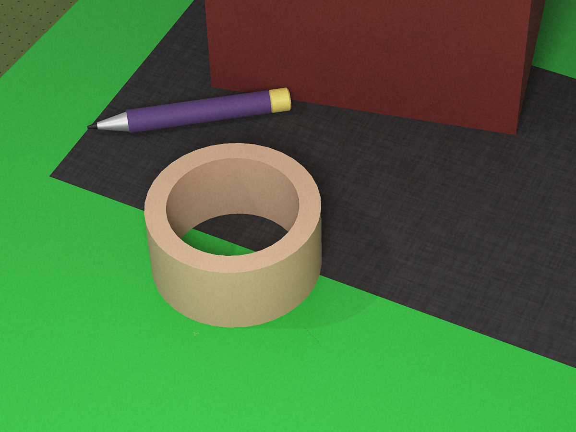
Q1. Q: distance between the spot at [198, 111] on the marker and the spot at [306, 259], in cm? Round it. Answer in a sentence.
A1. The straight-line distance between the spot at [198, 111] on the marker and the spot at [306, 259] is 16 centimetres.

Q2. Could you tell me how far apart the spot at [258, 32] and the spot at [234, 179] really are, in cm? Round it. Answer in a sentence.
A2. A string stretched from the spot at [258, 32] to the spot at [234, 179] would measure 11 centimetres.

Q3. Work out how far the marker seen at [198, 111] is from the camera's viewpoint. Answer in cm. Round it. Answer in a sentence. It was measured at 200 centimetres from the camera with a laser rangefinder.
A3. The range from the camera to the marker seen at [198, 111] is 200 centimetres.

